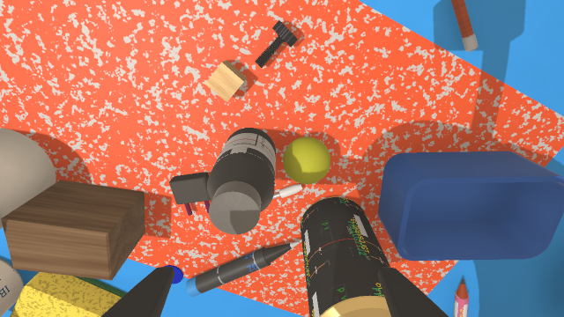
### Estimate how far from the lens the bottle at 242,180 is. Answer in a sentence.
It's about 175 millimetres away.

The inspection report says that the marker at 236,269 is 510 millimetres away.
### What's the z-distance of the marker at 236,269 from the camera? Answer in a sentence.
You said it's 510 millimetres.

